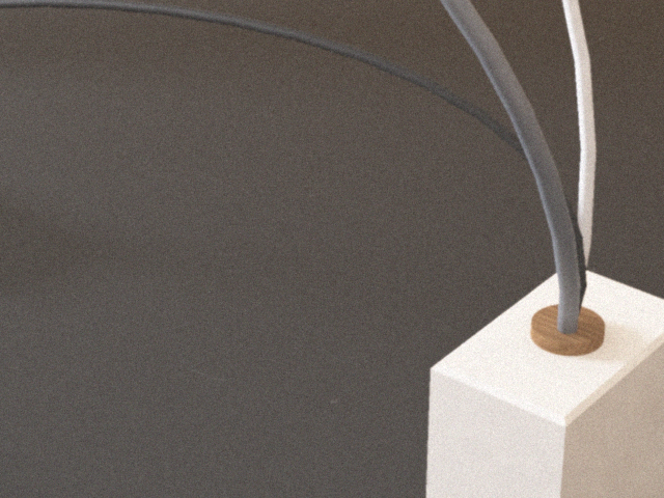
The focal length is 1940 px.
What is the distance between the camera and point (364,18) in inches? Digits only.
44.4
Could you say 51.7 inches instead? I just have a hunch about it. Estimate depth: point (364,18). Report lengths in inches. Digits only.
44.4
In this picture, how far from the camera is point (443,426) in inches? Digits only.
25.9
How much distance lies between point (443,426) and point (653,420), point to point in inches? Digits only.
3.1
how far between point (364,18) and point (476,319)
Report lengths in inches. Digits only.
12.8
